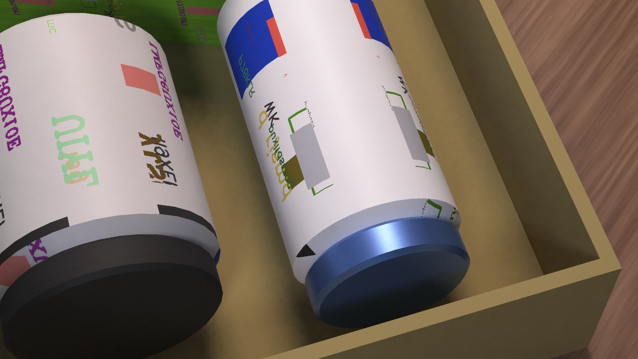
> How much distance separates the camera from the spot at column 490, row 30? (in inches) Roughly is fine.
around 18 in
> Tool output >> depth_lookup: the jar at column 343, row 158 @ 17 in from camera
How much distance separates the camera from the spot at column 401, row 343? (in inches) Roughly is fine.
around 16 in
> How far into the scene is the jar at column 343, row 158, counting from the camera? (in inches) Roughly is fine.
17 in
